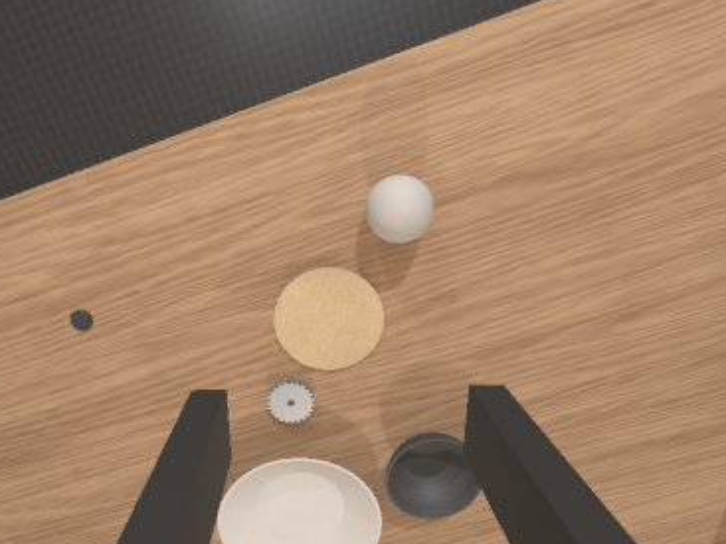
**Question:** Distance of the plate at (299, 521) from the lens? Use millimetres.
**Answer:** It's about 445 millimeters away.

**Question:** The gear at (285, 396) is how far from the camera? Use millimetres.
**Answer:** 395 millimeters or so.

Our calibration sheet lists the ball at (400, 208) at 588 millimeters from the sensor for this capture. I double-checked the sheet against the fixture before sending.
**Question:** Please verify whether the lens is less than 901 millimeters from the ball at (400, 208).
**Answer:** yes

